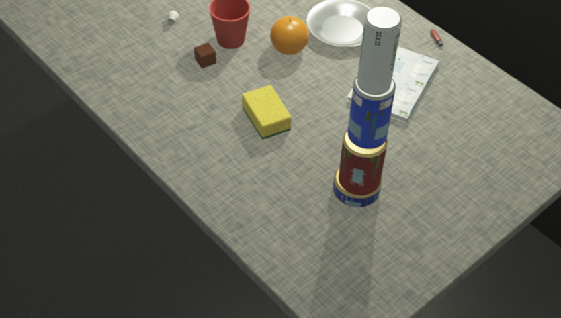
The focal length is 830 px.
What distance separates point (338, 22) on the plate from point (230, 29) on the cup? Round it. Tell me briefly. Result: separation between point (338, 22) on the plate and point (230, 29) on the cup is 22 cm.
22 cm, going by the figure you gave.
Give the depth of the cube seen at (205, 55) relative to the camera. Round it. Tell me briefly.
Depth: 145 cm.
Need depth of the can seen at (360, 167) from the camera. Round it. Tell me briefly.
120 cm from the camera.
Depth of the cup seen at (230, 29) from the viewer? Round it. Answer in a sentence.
It's 145 cm away.
